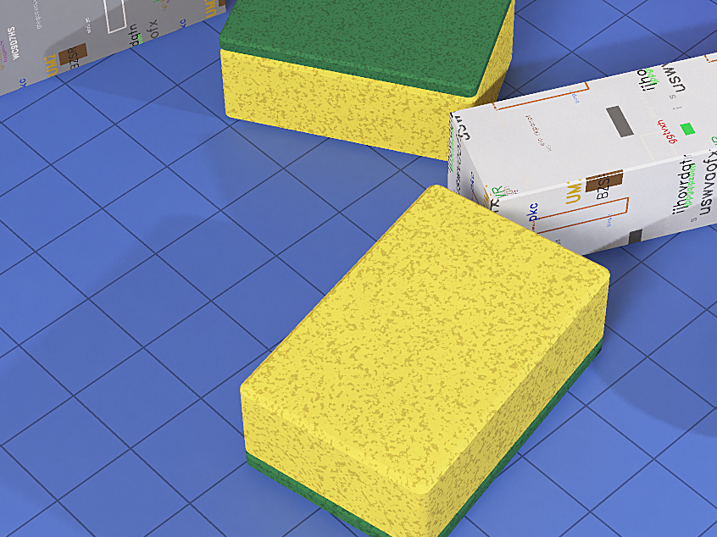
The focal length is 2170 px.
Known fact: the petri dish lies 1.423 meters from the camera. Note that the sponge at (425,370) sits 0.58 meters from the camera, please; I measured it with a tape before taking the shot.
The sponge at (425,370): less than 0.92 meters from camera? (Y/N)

Y

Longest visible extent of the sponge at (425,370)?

It's 0.098 meters long.

